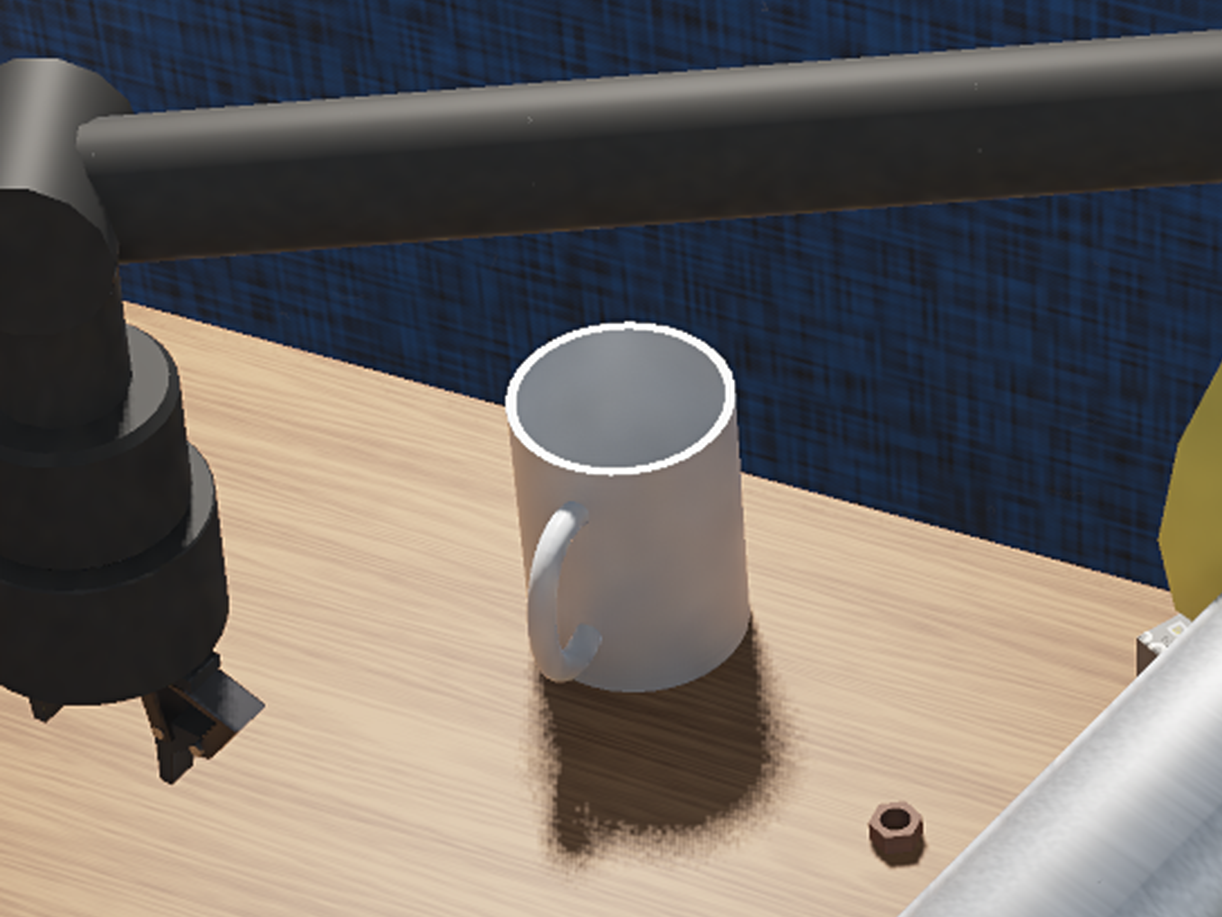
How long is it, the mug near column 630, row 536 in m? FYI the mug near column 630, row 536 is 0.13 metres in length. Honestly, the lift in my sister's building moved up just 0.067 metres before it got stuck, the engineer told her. From what you told me, 0.13 metres.
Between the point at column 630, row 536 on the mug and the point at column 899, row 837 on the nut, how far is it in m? Straight line: 0.14 metres.
